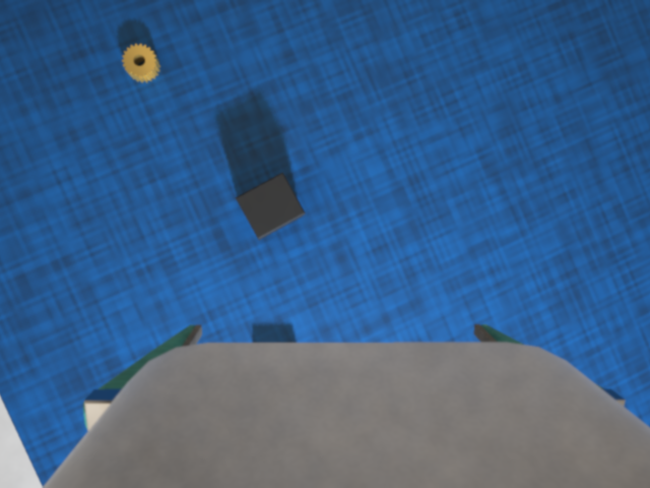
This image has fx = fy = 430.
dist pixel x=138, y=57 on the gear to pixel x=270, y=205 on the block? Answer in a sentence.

In the real scene, pixel x=138, y=57 on the gear and pixel x=270, y=205 on the block are separated by 13 centimetres, point to point.

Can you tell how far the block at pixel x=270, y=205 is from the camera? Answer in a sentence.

The block at pixel x=270, y=205 is at a depth of 25 centimetres.

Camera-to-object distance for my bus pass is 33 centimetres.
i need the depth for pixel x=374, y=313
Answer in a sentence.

Relative to the camera, pixel x=374, y=313 sits at a depth of 29 centimetres.

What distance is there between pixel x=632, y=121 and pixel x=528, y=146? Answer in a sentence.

The straight-line distance between pixel x=632, y=121 and pixel x=528, y=146 is 8 centimetres.

